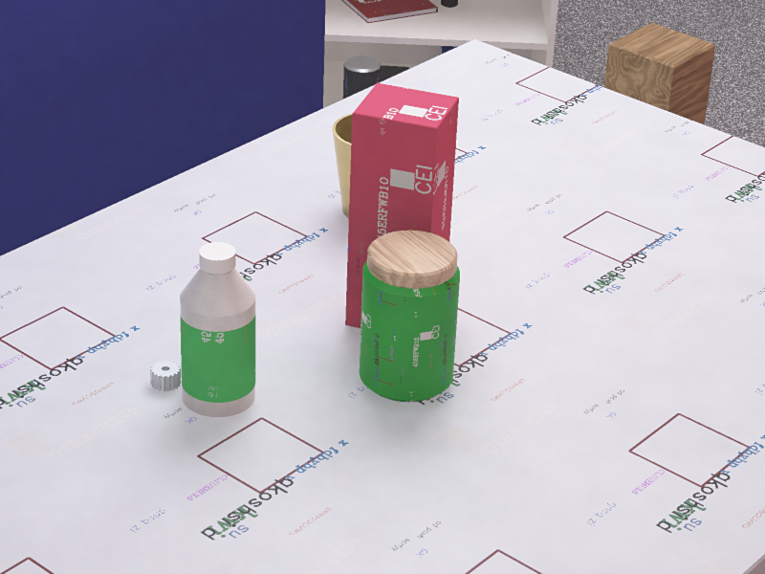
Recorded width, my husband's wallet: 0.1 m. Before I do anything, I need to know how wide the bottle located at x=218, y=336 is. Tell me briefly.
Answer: The physical width of the bottle located at x=218, y=336 comes out to 0.06 m.
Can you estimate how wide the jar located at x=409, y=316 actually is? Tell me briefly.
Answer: The physical width of the jar located at x=409, y=316 comes out to 0.08 m.
